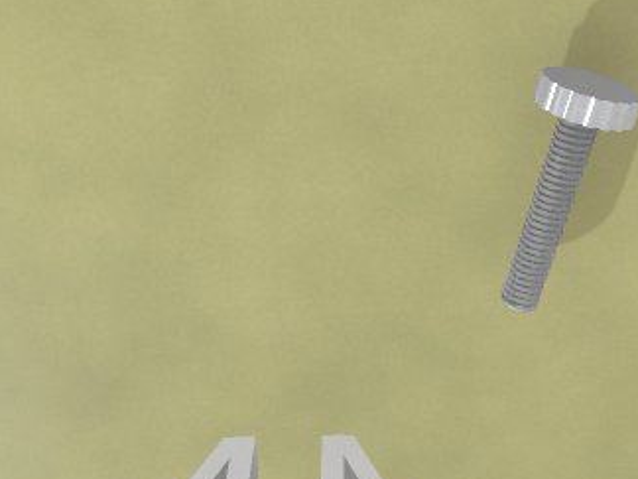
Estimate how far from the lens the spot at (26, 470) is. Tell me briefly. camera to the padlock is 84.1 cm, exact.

Depth: 22.8 cm.

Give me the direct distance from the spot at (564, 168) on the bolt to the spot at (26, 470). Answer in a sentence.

I'd say 14.4 cm.

